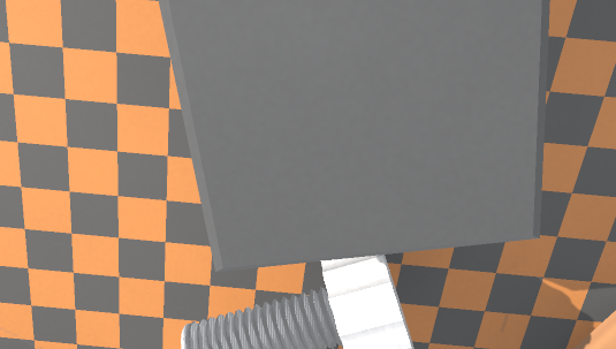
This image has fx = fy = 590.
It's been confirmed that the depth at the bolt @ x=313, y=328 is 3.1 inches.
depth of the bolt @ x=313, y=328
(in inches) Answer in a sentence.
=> The camera is 3.1 inches from the bolt @ x=313, y=328.
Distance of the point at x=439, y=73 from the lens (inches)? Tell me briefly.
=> Depth: 1.9 inches.
